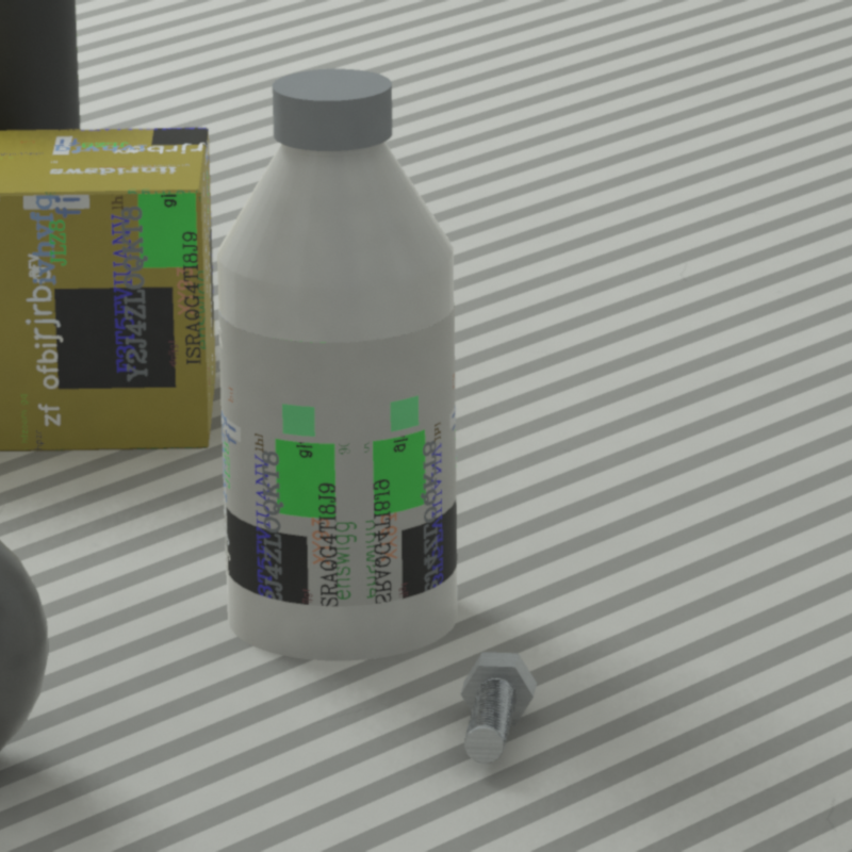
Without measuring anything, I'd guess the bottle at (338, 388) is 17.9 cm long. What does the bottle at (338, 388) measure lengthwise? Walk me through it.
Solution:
Distance from the camera ≈ 116.4 cm
Endpoints: (331, 69), (343, 659)
Size in pixels = √((343 - 331)² + (659 - 69)²) = 590 px
Focal length ≈ 4600 px
Actual size = distance from the camera × size in pixels / focal length = 116.4 × 590 / 4600 = 14.9 cm
